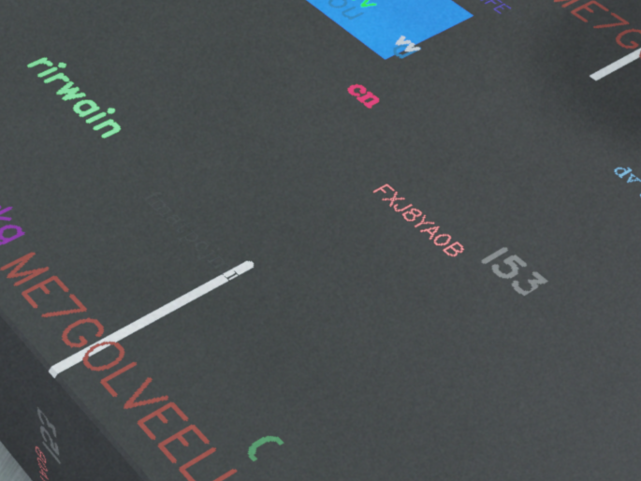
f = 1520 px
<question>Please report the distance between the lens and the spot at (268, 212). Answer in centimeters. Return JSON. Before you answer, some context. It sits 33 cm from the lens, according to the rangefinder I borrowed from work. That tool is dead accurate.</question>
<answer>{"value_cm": 33}</answer>
